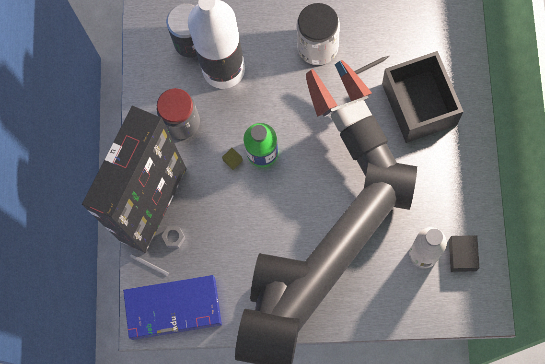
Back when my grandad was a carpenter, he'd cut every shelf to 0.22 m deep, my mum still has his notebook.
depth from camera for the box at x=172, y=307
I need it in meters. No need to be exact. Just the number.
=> 1.8
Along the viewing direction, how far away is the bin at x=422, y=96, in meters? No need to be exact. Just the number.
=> 1.9
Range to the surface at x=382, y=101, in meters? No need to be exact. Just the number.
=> 1.9
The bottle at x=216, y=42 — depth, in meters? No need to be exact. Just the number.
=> 1.7
